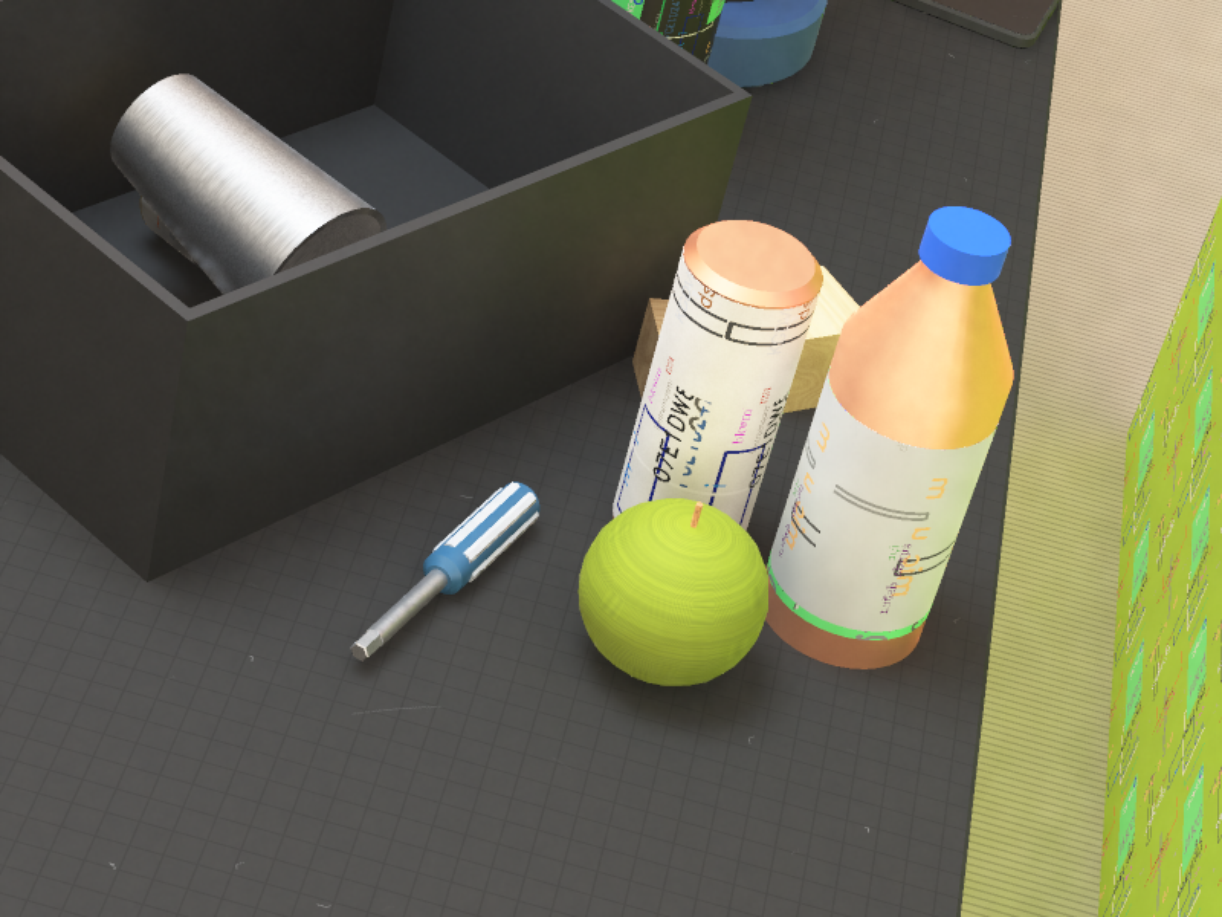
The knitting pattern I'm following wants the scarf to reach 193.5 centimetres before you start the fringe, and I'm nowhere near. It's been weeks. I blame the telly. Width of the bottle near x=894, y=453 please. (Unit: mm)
Approx. 63 mm
